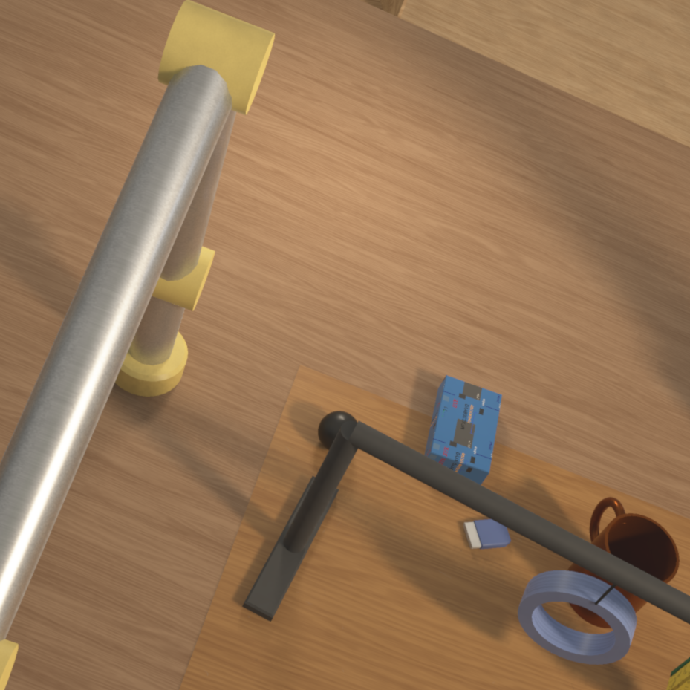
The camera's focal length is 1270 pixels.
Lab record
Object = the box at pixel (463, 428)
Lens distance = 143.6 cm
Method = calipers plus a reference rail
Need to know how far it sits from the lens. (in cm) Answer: 143.6 cm, going by the figure you gave.
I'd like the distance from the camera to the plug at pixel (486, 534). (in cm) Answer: That's 138.3 cm.
